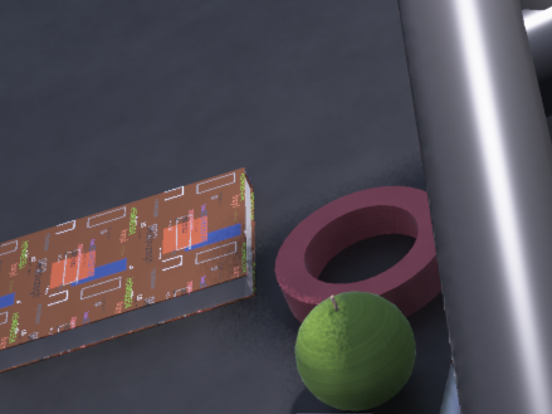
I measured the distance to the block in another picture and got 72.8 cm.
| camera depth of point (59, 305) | 129.2 cm |
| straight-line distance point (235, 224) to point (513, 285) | 65.1 cm |
